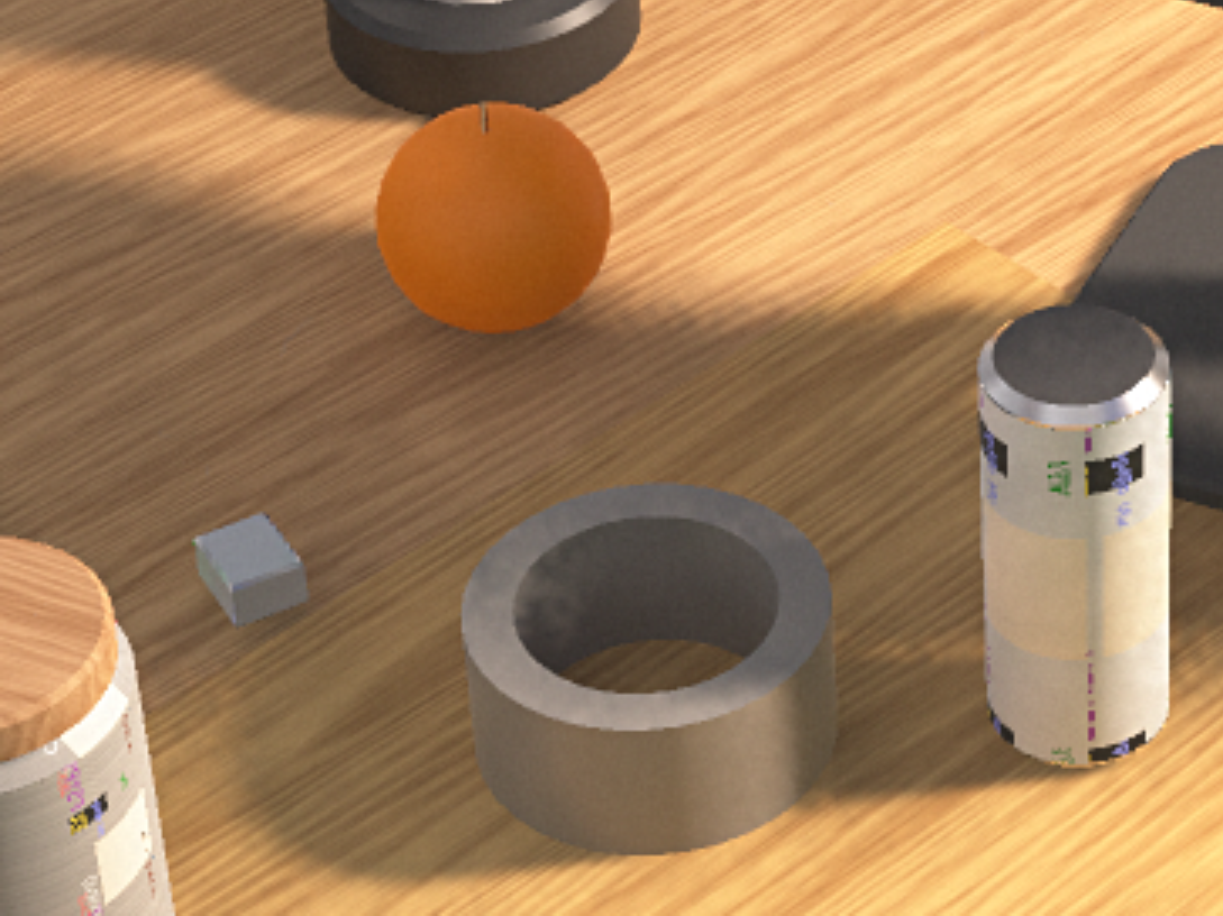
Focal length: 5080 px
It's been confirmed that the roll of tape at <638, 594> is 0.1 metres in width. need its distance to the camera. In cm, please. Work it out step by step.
Actual size = 10.0 cm (your figure)
Edges: (468, 679), (835, 660)
Size in the image = sqrt((835 - 468)**2 + (679 - 660)**2) = 367 px
Depth = focal length * actual size / size in the image = 5080 * 10.0 / 367 = 138.4 cm
